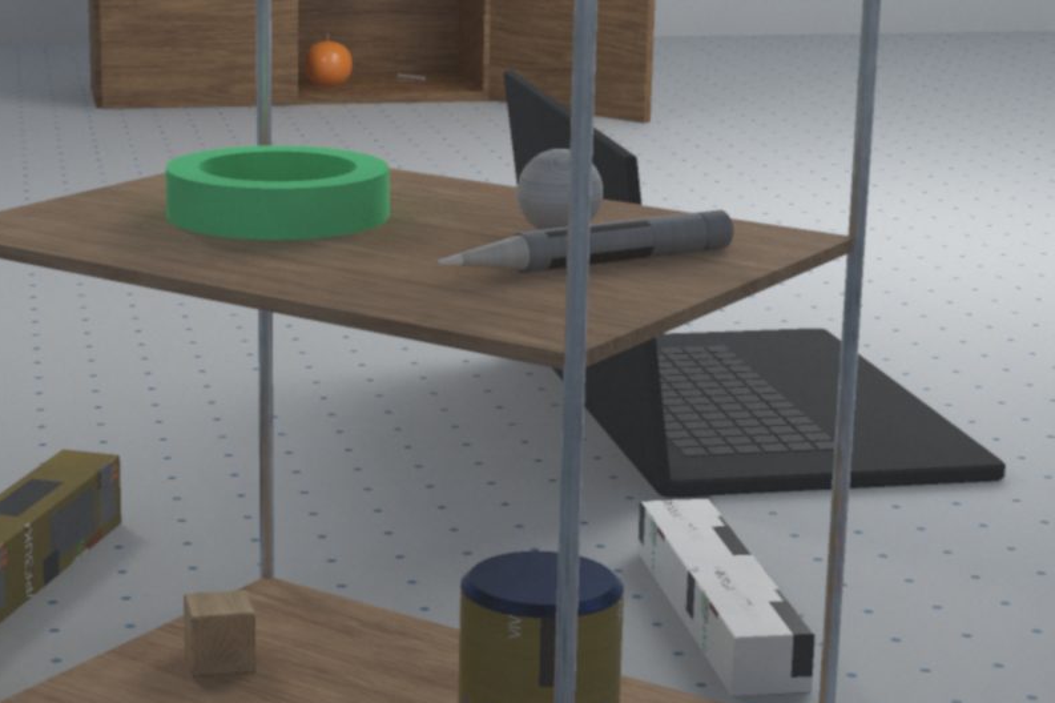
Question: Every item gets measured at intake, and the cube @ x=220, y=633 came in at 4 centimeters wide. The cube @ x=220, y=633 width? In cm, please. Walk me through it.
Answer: Actual size ≈ 4.0 cm (as stated)
So the width is 4.0 cm.
